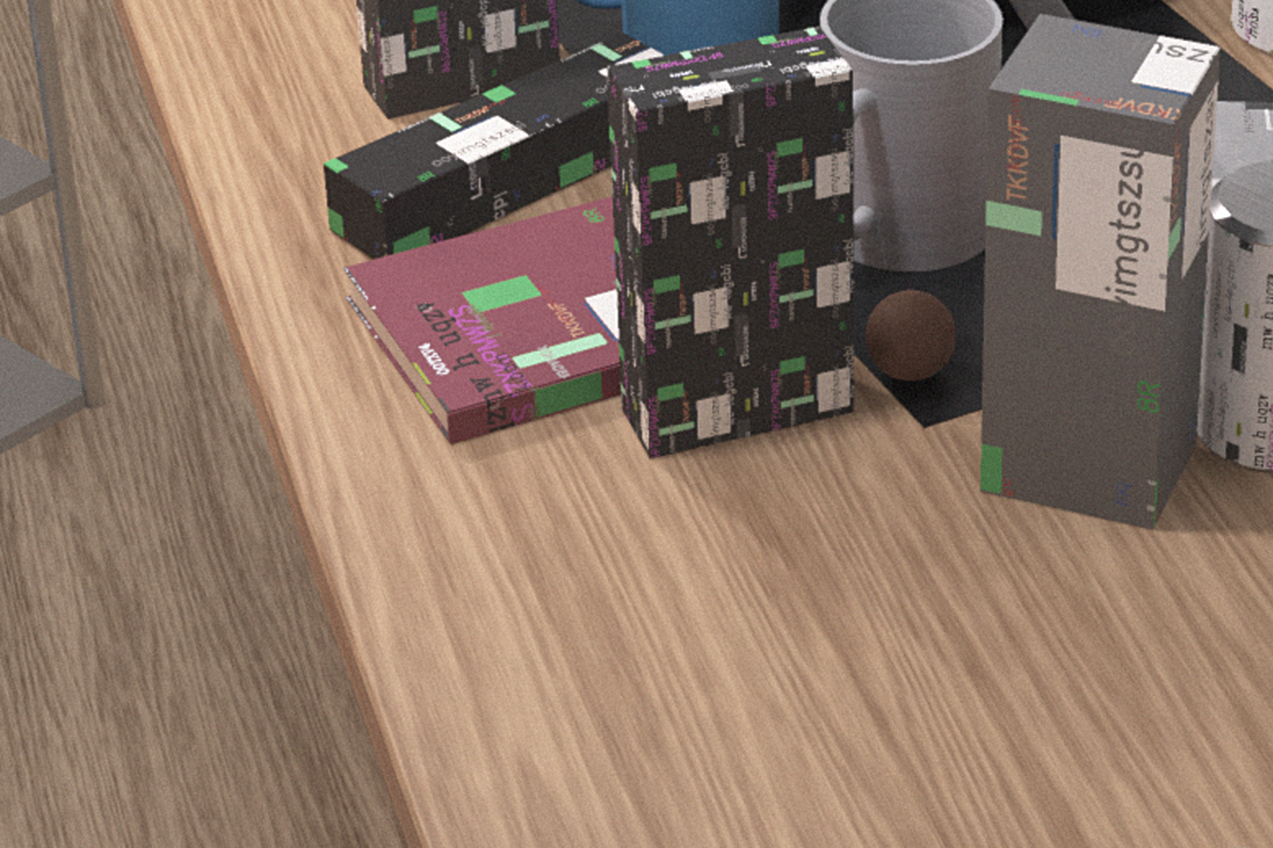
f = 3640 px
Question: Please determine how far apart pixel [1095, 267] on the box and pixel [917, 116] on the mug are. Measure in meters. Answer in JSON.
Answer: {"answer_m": 0.2}

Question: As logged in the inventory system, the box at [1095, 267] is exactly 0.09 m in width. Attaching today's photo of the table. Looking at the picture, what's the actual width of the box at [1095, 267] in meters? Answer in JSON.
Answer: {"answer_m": 0.09}

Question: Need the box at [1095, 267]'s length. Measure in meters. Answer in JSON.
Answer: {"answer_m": 0.2}

